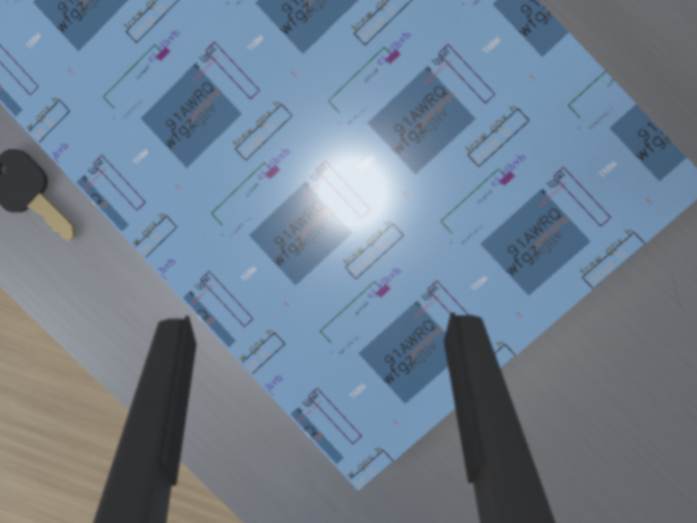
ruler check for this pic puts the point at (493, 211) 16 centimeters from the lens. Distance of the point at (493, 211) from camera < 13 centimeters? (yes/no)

no

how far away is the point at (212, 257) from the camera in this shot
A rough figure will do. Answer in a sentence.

That's 16 centimeters.

